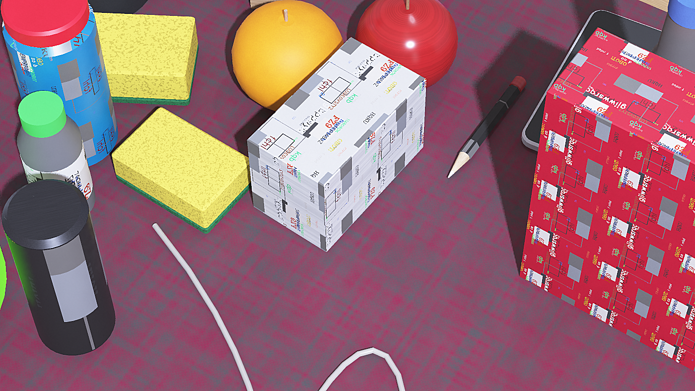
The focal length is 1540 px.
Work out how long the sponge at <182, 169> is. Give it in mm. 91 millimetres
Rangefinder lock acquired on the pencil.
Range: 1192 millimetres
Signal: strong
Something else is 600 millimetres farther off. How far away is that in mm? 1792 millimetres
